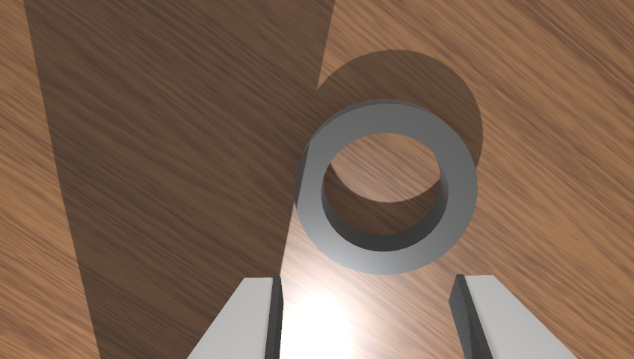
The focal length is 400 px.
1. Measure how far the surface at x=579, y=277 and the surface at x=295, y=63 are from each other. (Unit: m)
about 0.237 m
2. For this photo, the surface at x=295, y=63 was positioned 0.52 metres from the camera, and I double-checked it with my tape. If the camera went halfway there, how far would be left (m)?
0.26 m
